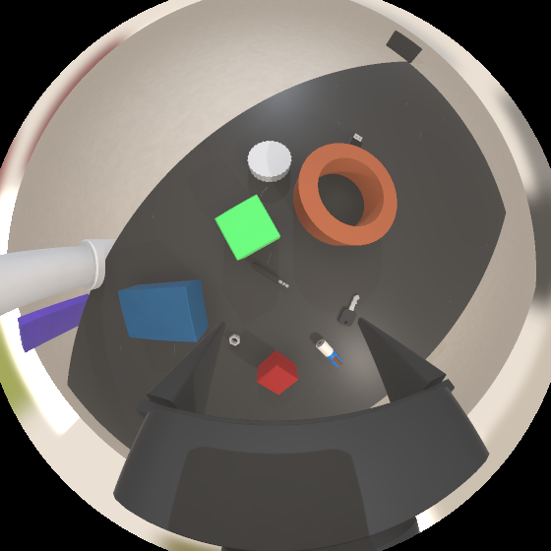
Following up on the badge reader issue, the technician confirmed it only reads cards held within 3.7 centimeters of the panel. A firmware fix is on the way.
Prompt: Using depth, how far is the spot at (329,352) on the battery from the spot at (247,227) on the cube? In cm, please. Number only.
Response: 18.5

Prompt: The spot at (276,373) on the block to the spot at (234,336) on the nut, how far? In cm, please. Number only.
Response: 7.1

